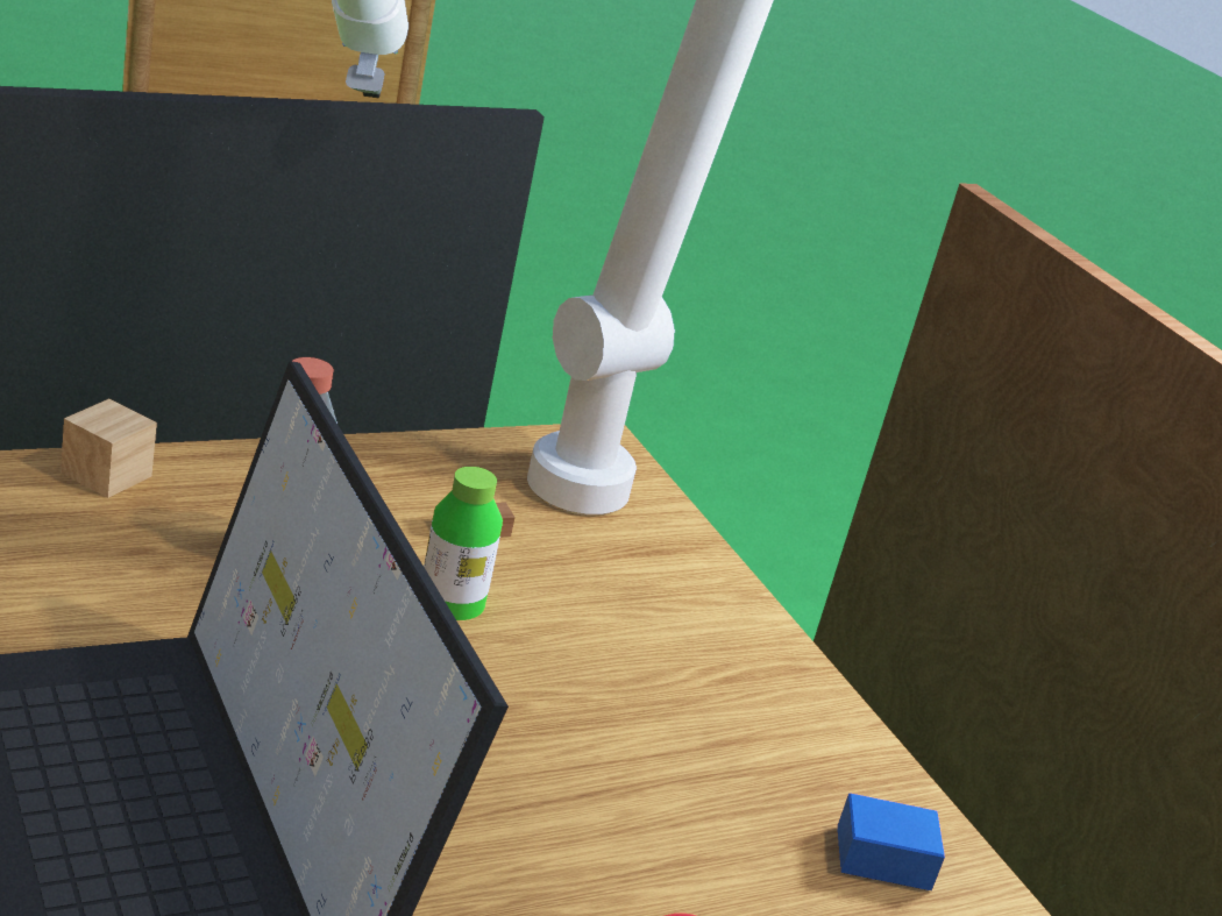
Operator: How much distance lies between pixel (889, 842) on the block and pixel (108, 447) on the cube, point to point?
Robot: About 626 millimeters apart.
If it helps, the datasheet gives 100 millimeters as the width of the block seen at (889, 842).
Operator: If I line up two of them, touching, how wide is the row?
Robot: That would be 200 millimeters.
